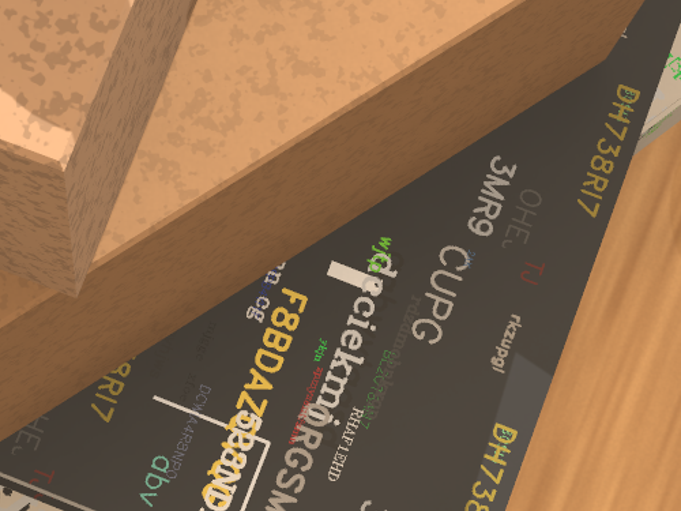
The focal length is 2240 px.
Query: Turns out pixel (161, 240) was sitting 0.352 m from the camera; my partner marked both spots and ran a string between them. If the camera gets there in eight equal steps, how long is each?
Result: 0.044 m.
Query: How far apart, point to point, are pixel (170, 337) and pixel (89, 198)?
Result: 0.136 m.
